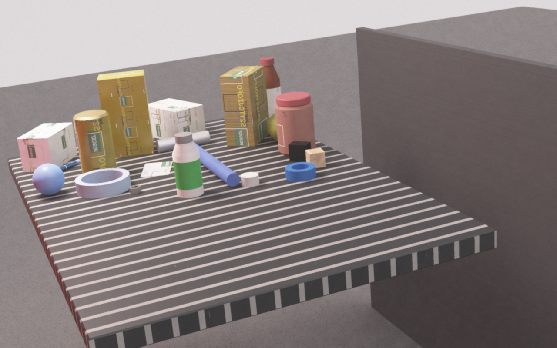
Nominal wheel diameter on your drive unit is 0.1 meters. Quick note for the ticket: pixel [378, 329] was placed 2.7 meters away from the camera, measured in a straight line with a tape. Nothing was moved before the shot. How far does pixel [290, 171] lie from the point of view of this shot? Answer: That's 1.83 meters.
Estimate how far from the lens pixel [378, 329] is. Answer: That's 2.7 meters.
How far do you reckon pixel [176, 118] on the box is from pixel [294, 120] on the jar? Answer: I get 0.38 meters.
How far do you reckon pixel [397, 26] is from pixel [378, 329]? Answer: Straight line: 6.49 meters.
